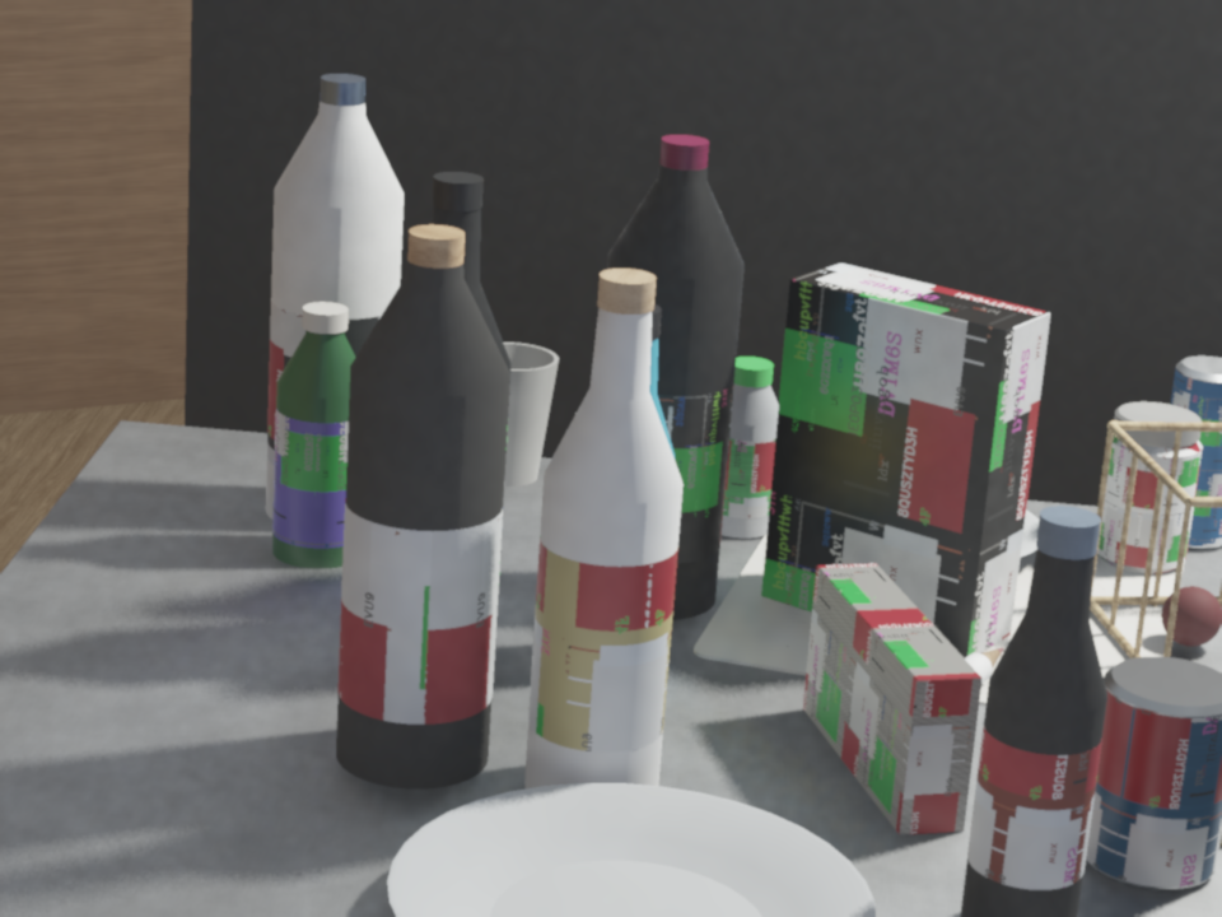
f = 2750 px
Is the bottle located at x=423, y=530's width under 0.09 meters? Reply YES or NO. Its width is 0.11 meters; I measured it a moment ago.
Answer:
NO.
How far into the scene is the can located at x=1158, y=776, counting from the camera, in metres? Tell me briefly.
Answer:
The camera is separated from the can located at x=1158, y=776 by 1.85 meters.
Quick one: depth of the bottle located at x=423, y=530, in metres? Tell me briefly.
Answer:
Seen from the camera, the bottle located at x=423, y=530 lies at a depth of 1.89 meters.
